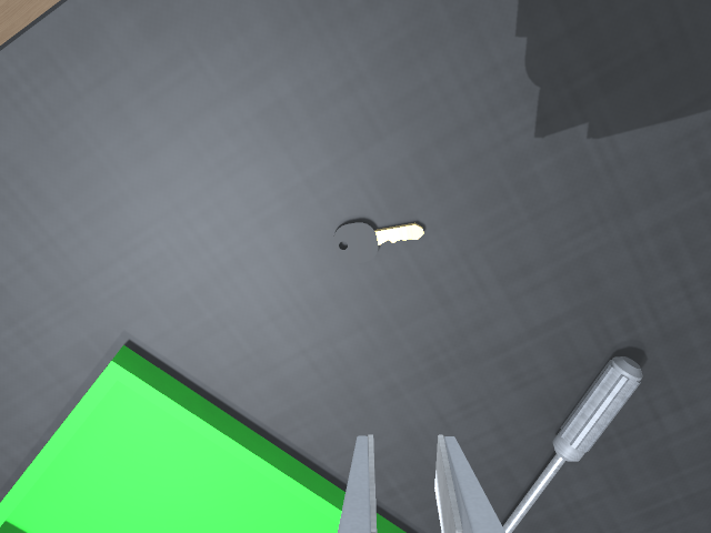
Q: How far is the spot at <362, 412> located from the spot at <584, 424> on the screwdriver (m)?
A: 0.106
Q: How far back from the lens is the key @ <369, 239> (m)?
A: 0.272
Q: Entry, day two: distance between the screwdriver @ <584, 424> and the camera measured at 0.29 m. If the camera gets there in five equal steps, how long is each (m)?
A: 0.058
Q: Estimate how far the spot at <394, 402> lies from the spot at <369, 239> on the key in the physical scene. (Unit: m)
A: 0.088
